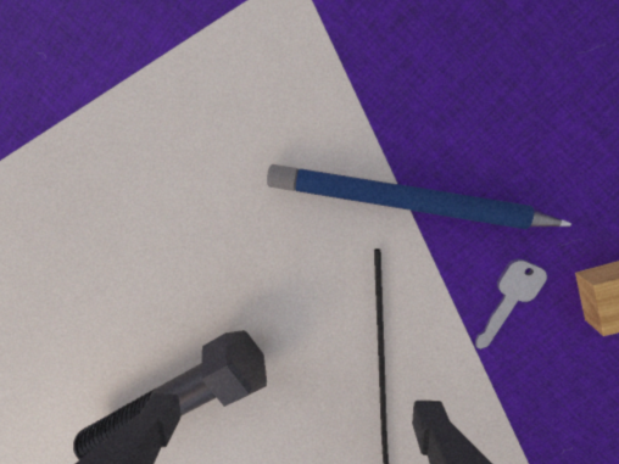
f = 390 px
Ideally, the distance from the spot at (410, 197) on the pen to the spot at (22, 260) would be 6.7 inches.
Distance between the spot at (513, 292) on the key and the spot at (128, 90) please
8 inches.
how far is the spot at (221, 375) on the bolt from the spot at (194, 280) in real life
2 inches.
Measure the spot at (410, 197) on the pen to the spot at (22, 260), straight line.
8.1 inches.
